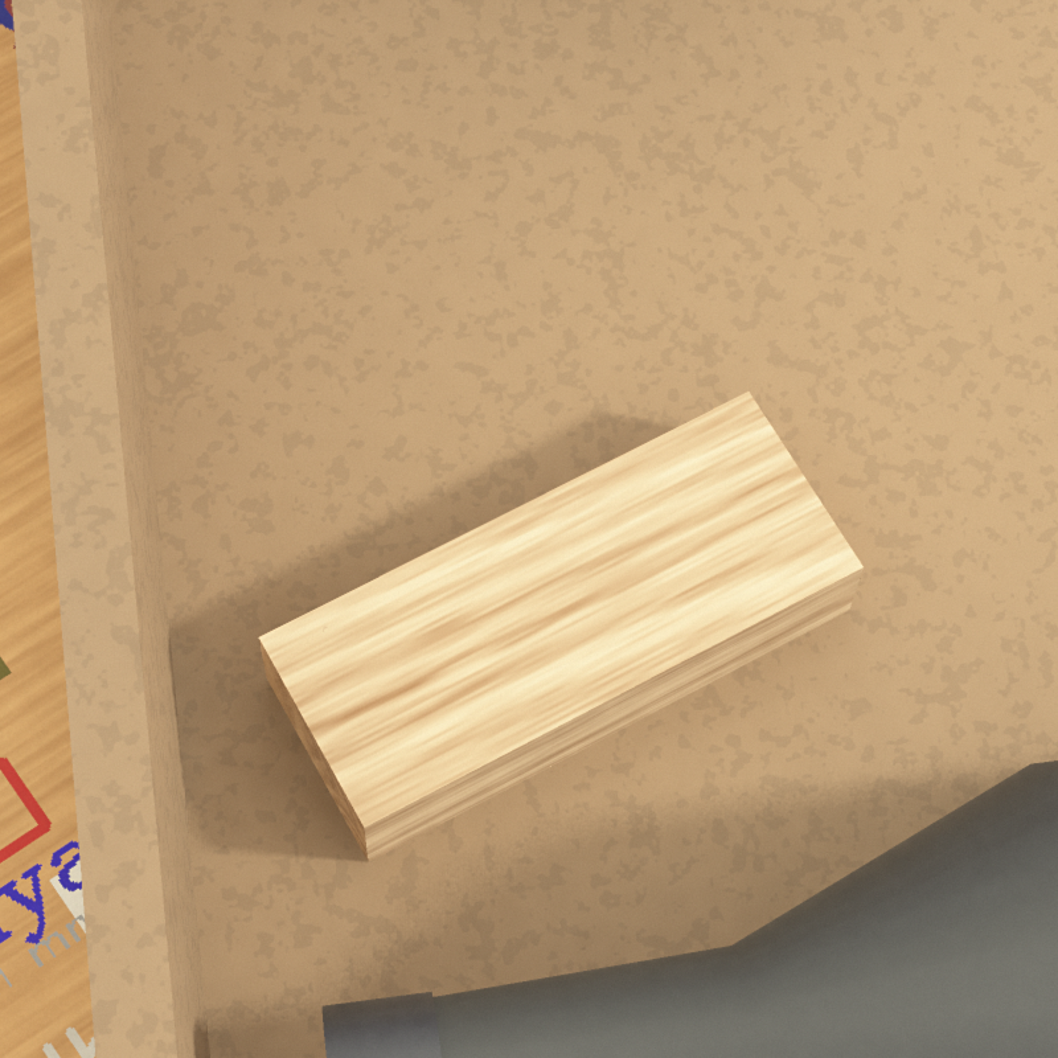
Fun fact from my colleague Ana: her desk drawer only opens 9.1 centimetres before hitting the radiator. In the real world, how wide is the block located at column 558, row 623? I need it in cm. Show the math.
Depth ≈ 49.1 cm
Endpoints: (507, 513), (620, 728)
Size in the image = √((620 - 507)² + (728 - 513)²) = 243 px
Focal length ≈ 2820 px
Physical size = depth · size in the image / focal length = 49.1 · 243 / 2820 = 4.2 cm
